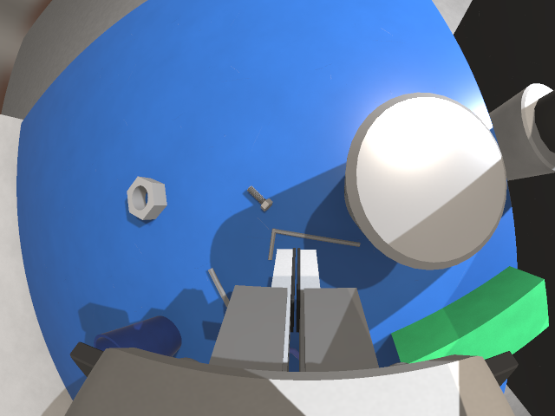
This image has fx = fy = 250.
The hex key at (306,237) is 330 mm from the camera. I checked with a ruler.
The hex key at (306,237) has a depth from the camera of 330 mm.
